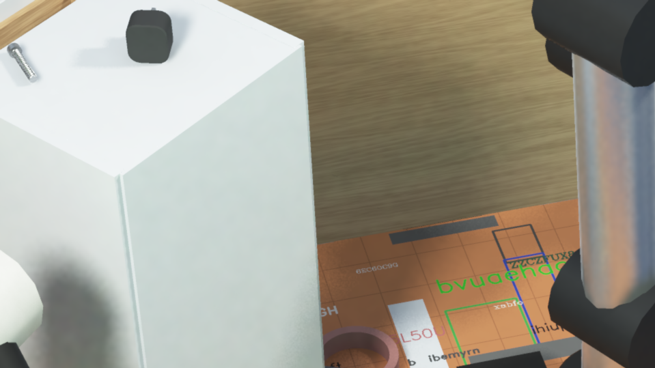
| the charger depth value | 2.32 m. |
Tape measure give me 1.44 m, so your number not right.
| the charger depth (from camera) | 1.44 m. |
